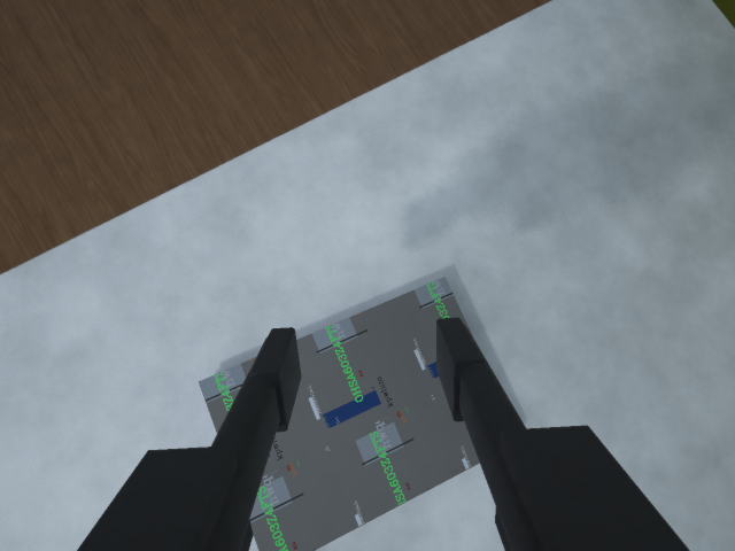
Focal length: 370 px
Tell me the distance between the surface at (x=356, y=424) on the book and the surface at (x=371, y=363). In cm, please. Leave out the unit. 4.1
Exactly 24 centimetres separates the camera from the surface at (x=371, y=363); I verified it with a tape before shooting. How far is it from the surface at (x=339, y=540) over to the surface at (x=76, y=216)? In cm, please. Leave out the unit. 123.1
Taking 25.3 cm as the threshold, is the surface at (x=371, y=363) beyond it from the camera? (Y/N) N
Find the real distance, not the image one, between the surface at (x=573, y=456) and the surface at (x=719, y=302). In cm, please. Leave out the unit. 30.8
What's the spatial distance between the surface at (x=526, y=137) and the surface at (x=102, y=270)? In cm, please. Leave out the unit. 32.2
